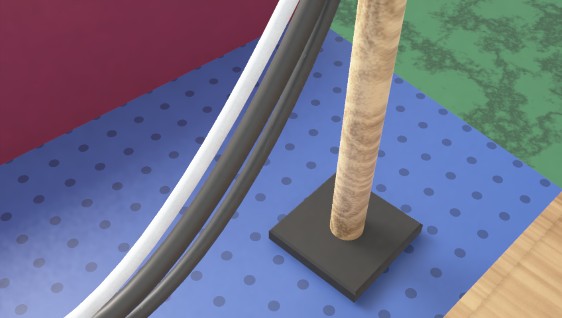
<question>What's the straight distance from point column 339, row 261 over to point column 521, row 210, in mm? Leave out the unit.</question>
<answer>189</answer>
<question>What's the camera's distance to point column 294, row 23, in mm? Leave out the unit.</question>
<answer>354</answer>
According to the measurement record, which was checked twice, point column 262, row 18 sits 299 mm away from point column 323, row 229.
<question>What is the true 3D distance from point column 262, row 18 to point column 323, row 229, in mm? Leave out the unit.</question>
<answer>299</answer>
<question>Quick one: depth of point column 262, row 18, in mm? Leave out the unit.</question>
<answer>774</answer>
